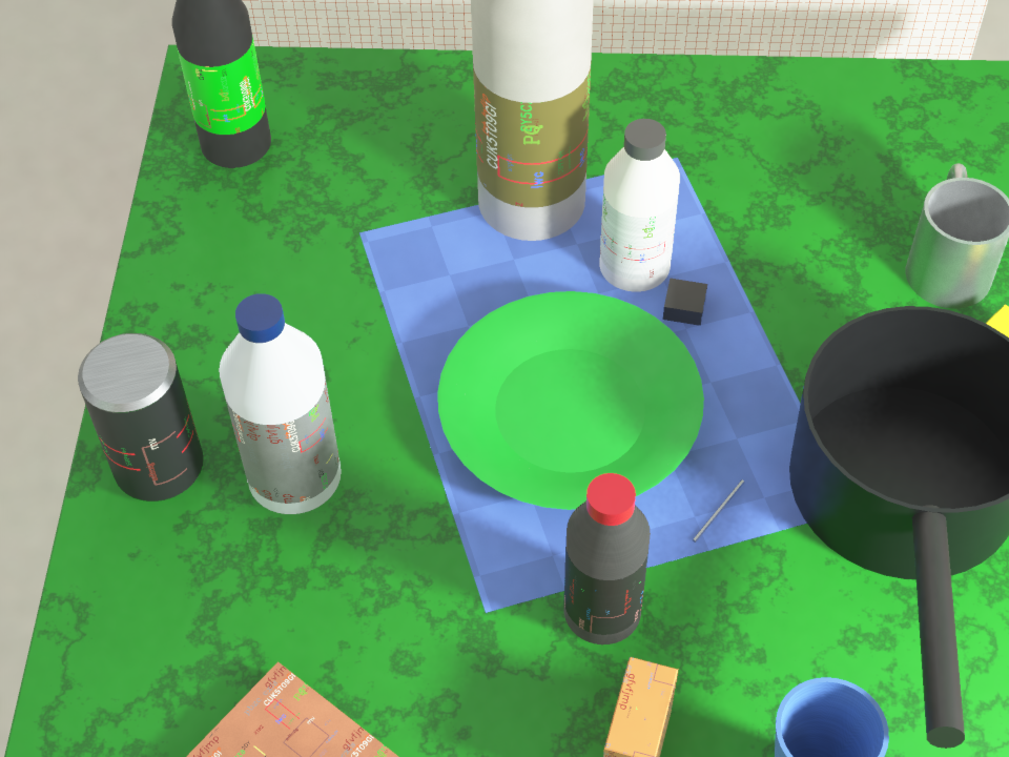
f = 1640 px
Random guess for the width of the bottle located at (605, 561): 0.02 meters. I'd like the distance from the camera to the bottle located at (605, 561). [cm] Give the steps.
Actual size ≈ 5.1 cm
Endpoints: (566, 556), (646, 561)
Size in pixels = √((646 - 566)² + (561 - 556)²) = 80 px
Depth = focal length · actual size / size in pixels = 1640 · 5.1 / 80 = 104.5 cm
